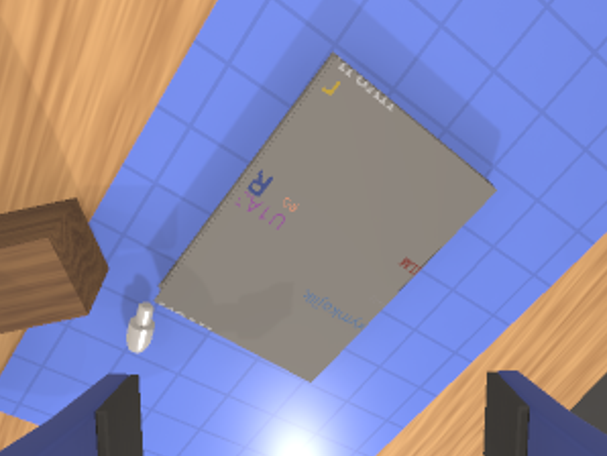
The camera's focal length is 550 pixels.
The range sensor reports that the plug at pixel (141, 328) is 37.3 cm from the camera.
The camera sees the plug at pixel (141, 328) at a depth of 37.3 cm.
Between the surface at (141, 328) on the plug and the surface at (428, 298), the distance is 20.2 cm.
